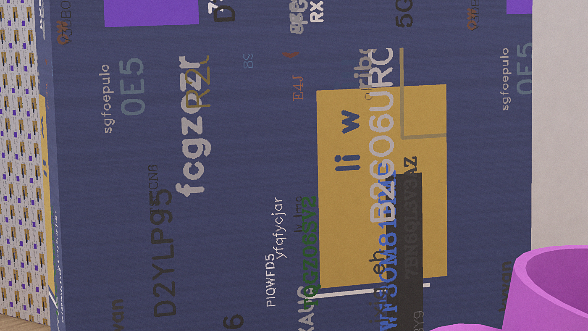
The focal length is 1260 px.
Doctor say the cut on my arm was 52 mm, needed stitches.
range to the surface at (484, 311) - 586 mm
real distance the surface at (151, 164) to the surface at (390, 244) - 116 mm
